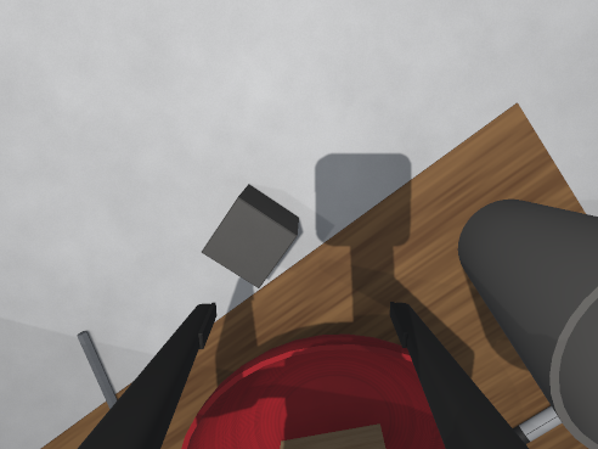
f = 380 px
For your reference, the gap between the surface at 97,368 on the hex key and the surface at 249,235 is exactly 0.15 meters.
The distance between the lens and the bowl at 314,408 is 0.26 meters.
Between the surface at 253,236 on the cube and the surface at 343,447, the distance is 0.157 meters.
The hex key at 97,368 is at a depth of 0.254 meters.
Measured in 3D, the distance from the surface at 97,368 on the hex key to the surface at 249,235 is 0.15 meters.
